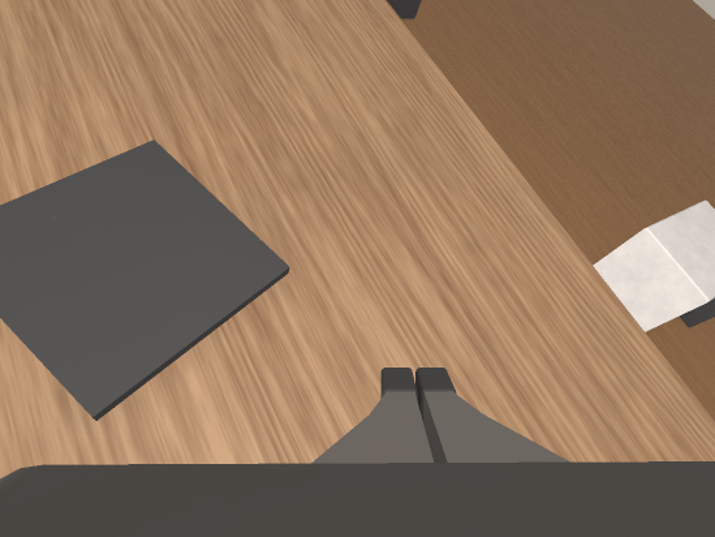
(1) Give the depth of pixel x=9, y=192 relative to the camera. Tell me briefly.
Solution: Around 207 millimeters.
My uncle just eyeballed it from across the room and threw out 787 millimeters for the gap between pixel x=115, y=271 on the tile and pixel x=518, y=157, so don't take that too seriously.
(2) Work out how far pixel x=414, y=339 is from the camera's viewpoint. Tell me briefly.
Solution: It's about 224 millimeters away.
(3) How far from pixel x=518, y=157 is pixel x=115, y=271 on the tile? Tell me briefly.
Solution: They're about 1688 millimeters apart.
